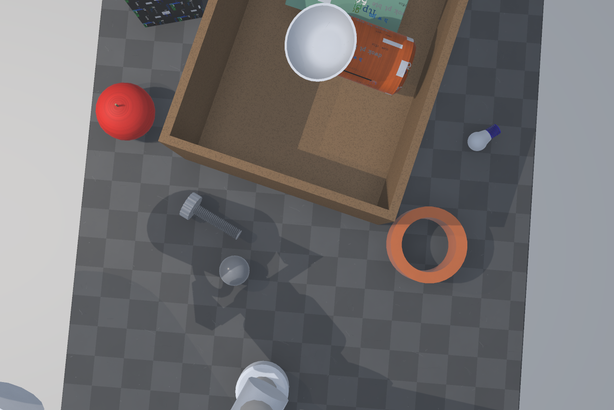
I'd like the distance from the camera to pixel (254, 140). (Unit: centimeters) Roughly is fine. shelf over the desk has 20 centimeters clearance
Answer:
The camera is 91 centimeters from pixel (254, 140).
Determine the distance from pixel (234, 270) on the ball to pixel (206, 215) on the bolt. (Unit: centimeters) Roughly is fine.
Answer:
That's roughly 9 centimeters.
